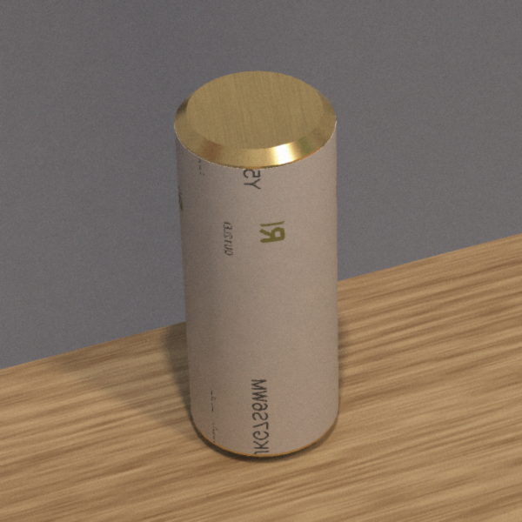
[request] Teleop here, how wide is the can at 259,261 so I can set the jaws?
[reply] For the can at 259,261, the width is 5.2 cm.
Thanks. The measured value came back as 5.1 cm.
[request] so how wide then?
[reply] Measured across, the can at 259,261 comes to 5.1 cm.
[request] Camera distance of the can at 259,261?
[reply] In camera coordinates, the can at 259,261 has a depth of 78.5 cm.
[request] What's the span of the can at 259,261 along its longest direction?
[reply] The overall length of the can at 259,261 works out to 13.6 cm.
